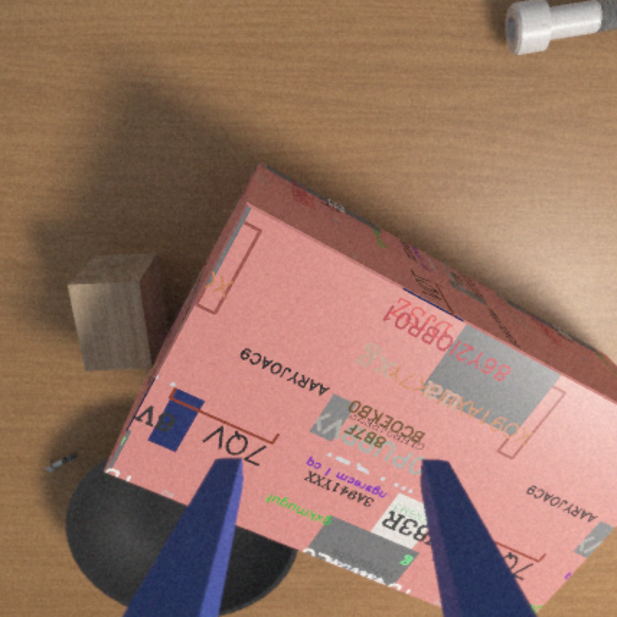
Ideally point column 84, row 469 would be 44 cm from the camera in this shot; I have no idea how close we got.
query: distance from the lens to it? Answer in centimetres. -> 33 cm from the camera.
